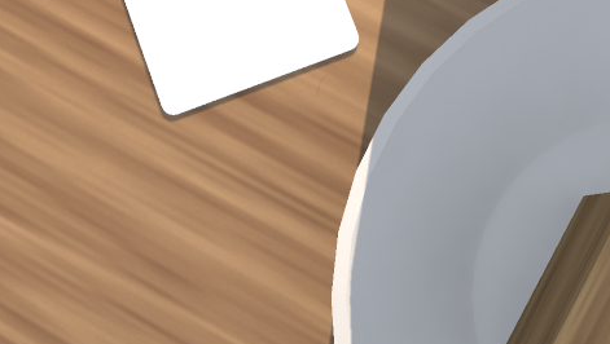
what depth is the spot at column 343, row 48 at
Roughly 16.4 cm.
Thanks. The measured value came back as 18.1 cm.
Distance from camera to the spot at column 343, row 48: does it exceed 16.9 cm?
Yes.
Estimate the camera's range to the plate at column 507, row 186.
Roughly 17.4 cm.
